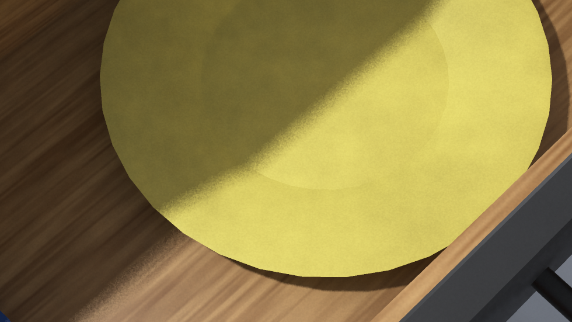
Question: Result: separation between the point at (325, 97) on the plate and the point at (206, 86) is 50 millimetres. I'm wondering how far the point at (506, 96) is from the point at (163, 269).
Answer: 153 millimetres

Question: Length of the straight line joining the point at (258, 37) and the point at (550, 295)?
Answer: 175 millimetres

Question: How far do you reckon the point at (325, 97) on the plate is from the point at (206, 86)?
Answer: 50 millimetres

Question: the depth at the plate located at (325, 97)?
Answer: 377 millimetres

